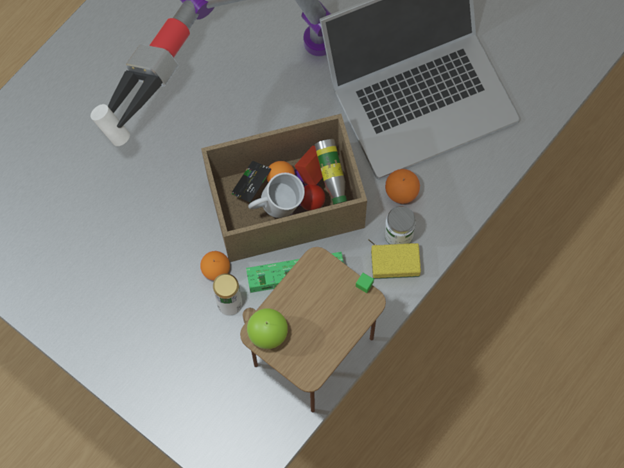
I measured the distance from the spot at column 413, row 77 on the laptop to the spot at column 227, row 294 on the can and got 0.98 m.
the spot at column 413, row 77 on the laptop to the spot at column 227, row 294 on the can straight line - 0.98 m
